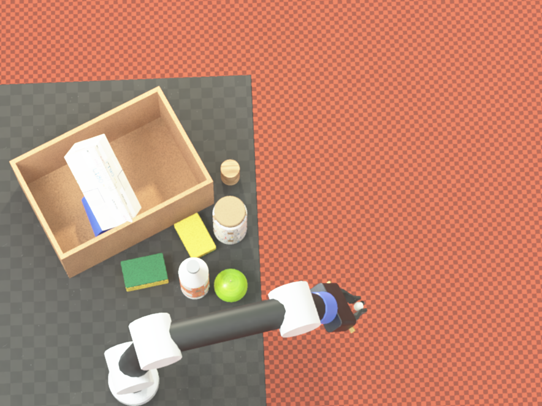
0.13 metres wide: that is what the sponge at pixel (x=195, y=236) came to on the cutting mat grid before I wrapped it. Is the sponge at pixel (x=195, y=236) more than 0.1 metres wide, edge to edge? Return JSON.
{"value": true}
